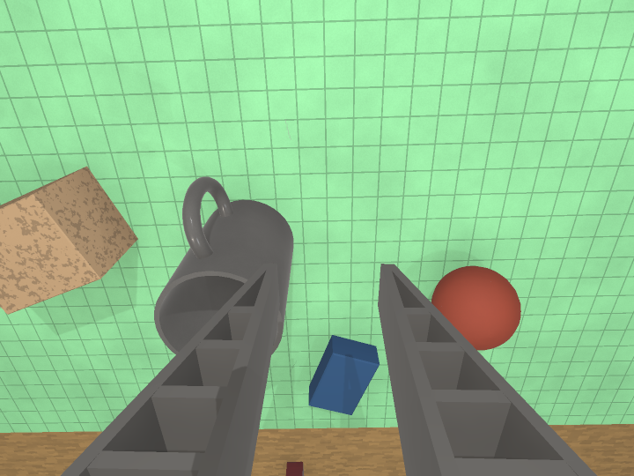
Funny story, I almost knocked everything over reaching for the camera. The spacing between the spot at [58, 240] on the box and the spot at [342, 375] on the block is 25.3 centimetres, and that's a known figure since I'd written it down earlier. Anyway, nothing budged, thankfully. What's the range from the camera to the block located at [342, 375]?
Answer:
The camera is 34.8 centimetres from the block located at [342, 375].
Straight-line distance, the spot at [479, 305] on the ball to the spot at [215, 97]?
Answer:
I get 24 centimetres.
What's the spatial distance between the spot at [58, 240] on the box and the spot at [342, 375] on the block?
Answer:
No need to estimate: it's 25.3 centimetres.
